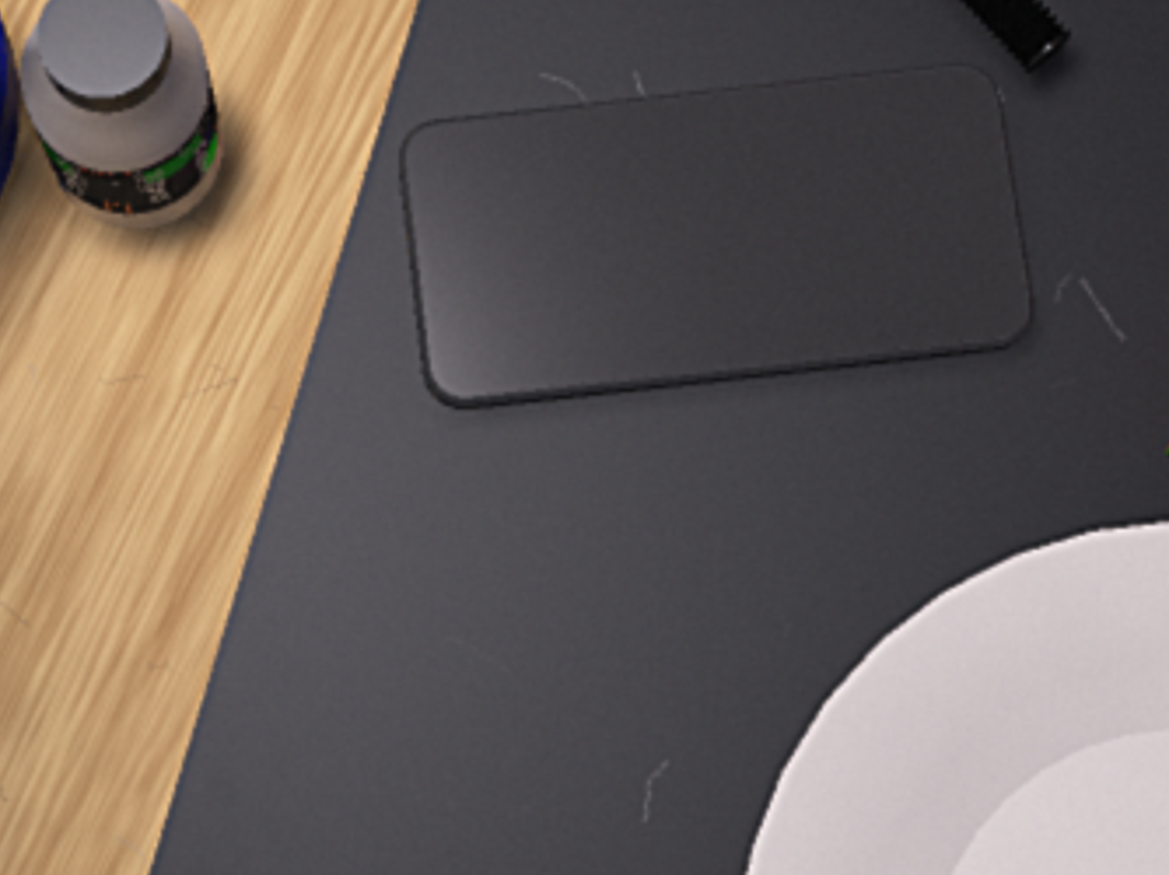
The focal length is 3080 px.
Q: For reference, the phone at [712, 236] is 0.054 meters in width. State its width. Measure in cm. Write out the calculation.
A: True size = 5.4 cm (given)
There's nothing to calculate: the width is 5.4 cm.
